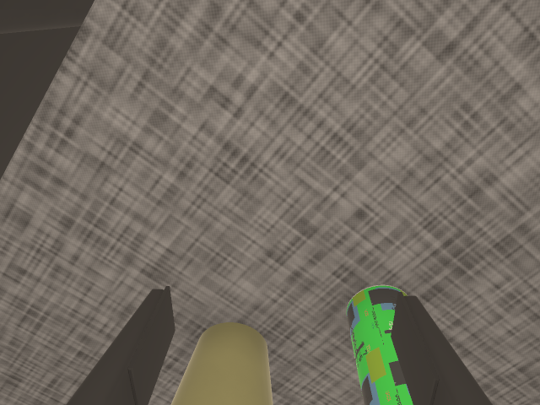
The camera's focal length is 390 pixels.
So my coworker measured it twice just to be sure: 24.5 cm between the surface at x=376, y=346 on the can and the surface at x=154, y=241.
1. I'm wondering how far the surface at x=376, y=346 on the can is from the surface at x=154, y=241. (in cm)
24.5
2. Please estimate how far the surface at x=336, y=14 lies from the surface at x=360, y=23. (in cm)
2.1
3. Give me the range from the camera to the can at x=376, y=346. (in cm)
35.7
